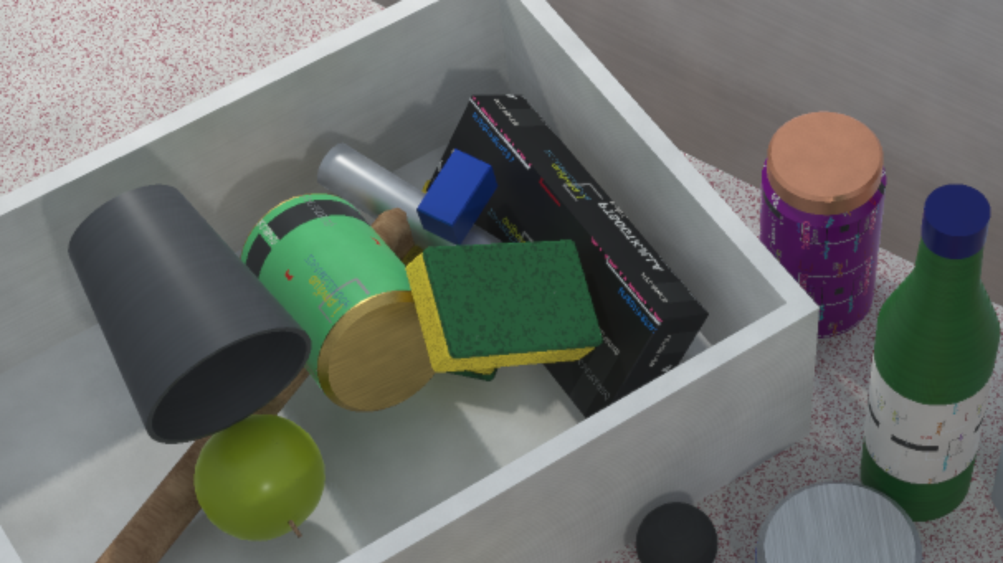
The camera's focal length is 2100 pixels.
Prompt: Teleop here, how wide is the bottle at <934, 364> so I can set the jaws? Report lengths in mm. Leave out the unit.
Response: 59

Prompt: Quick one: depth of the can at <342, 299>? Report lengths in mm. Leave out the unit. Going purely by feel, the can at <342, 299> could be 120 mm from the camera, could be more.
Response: 1061

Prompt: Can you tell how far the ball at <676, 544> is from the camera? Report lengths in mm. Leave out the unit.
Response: 1069

